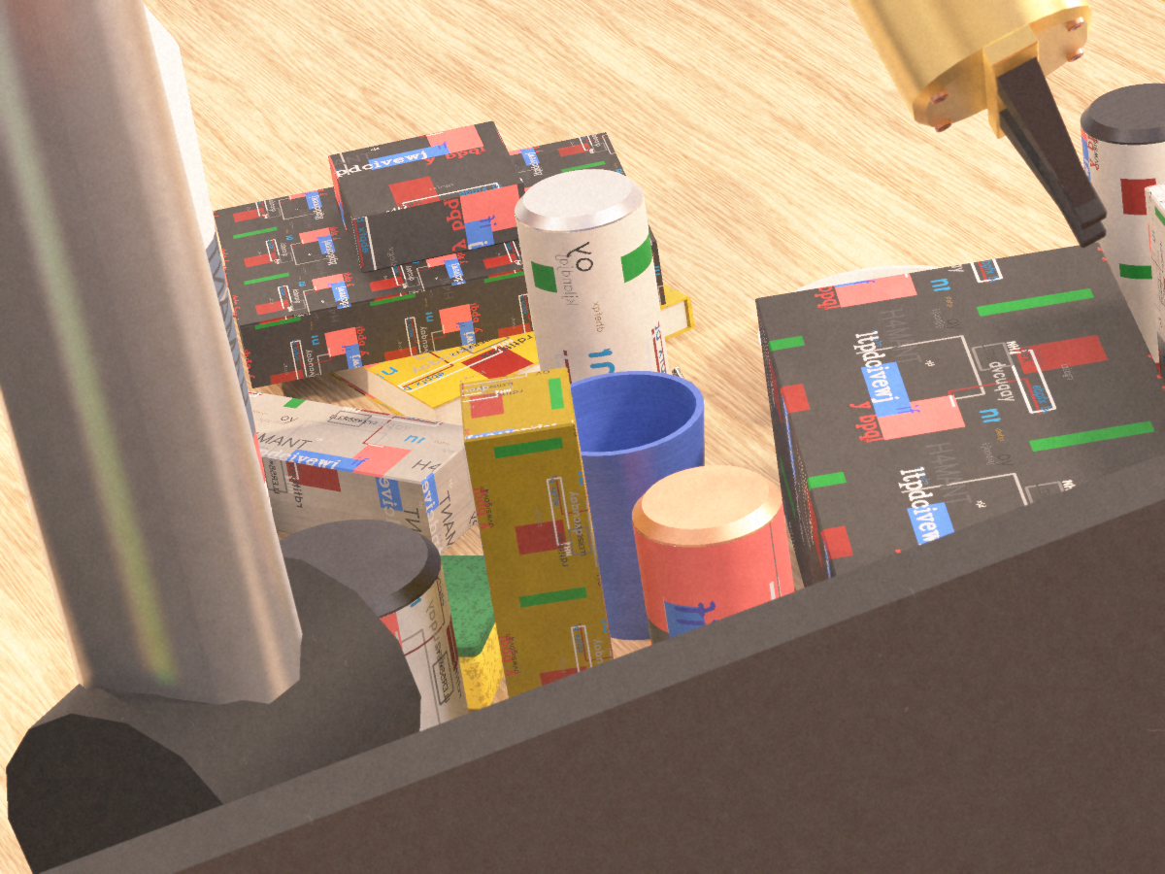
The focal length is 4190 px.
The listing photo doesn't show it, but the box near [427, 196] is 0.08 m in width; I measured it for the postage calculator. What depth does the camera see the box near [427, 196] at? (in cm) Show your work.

Real size = 8.0 cm, as given
Endpoints: (340, 215), (520, 176)
Size in the image = sqrt((520 - 340)^2 + (215 - 176)^2) = 184 px
Distance from the camera = focal length * real size / size in the image = 4190 * 8.0 / 184 = 182.2 cm
